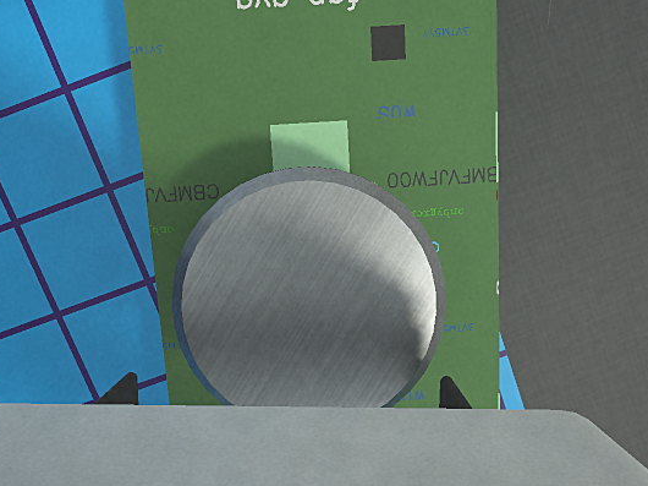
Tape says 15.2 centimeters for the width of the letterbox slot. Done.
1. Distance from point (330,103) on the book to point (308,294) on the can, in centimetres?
7 centimeters
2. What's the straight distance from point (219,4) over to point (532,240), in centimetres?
15.7 centimeters
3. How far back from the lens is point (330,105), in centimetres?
18.1 centimeters
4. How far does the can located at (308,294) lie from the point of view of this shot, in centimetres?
15.3 centimeters
